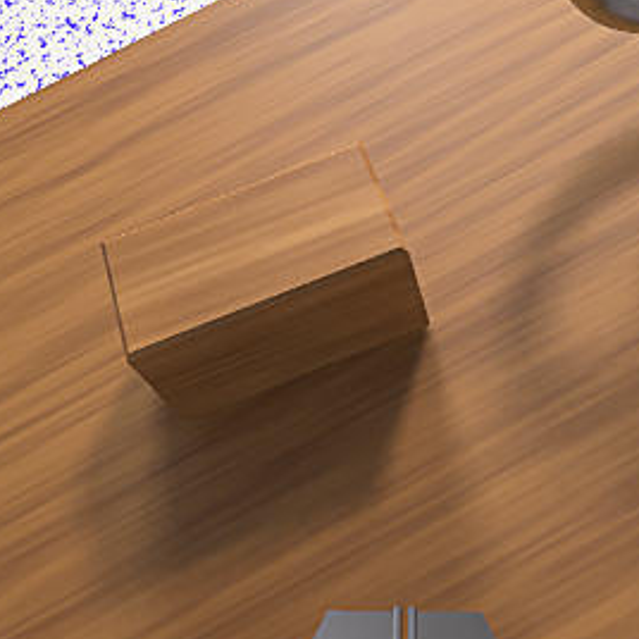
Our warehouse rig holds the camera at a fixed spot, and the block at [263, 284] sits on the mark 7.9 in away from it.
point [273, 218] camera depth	8.2 in
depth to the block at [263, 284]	7.9 in
